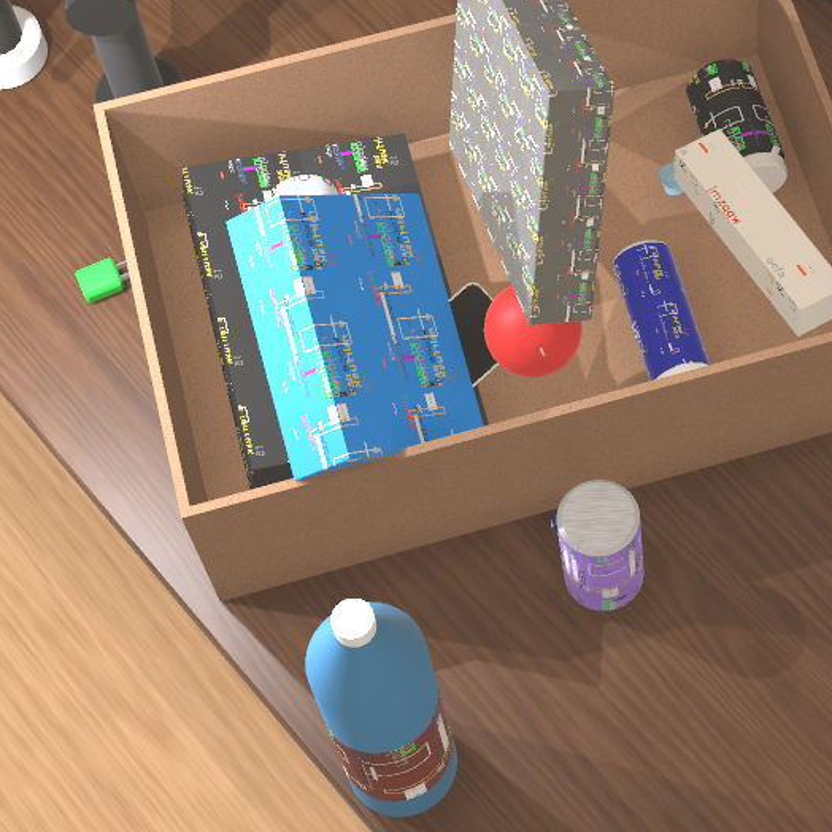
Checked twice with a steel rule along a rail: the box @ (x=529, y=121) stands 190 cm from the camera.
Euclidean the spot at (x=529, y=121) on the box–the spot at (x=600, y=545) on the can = 34 cm
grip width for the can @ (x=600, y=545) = 6 cm
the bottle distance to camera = 174 cm
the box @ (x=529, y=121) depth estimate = 190 cm
